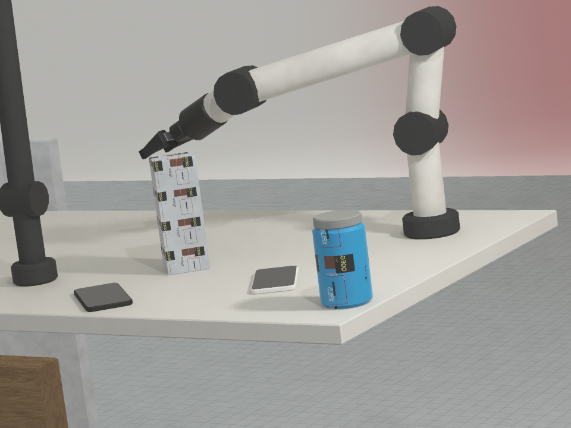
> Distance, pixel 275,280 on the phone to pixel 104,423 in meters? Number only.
2.11
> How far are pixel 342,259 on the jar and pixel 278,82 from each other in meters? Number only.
0.53
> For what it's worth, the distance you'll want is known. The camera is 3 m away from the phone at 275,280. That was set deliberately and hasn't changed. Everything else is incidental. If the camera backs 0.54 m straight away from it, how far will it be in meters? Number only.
3.54
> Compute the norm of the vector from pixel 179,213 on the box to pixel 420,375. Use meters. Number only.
2.04
